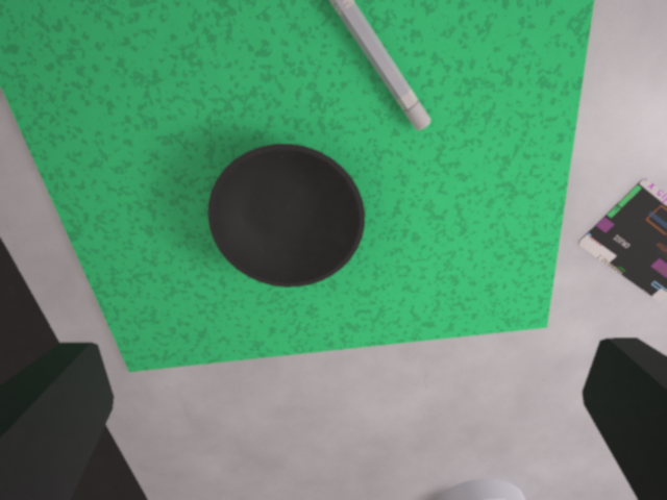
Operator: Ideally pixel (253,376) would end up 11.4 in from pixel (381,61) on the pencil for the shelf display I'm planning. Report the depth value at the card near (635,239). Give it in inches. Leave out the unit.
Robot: 11.2
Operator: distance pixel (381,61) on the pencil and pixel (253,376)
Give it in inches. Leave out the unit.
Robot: 9.4
